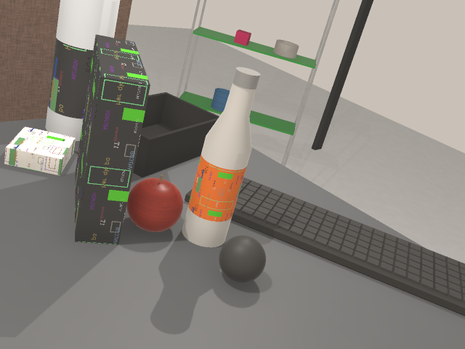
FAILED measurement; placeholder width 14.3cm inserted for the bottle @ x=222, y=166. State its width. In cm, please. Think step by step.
Distance ~ 66.2 cm
Opposite edges: (202, 150), (247, 163)
Span in the image = sqrt((247 - 202)**2 + (163 - 150)**2) = 47 px
Focal length ~ 540 px
Physical span = distance * span in the image / focal length = 66.2 * 47 / 540 = 5.8 cm
